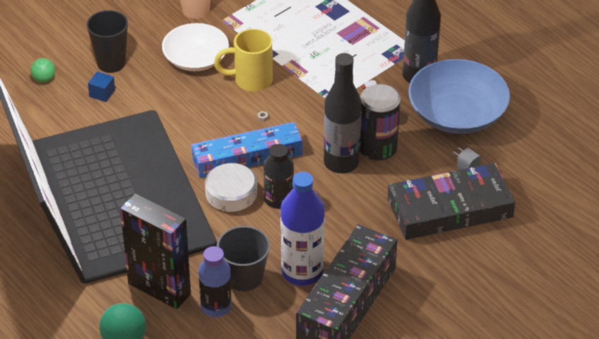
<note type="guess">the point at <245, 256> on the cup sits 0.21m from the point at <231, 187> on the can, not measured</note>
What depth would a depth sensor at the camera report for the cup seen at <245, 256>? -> ~2.69m
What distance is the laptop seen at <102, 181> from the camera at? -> ~2.81m
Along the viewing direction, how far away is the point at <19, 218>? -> ~2.77m
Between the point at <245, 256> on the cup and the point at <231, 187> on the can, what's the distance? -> ~0.14m
